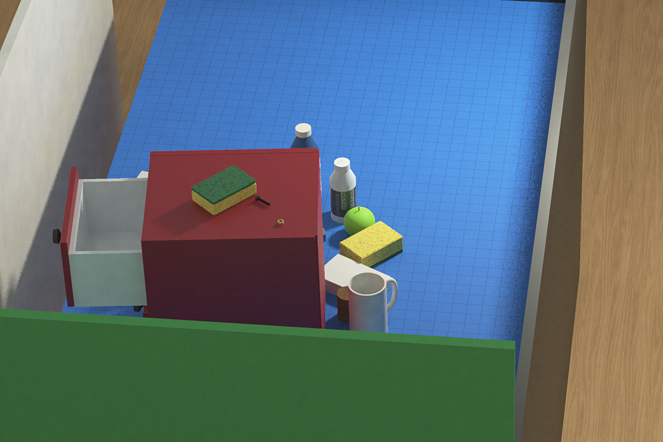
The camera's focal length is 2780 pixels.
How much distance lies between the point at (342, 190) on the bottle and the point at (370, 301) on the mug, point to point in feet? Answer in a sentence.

It's about 1.2 feet.

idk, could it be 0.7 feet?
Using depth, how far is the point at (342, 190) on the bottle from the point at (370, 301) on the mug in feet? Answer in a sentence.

They're about 1.2 feet apart.

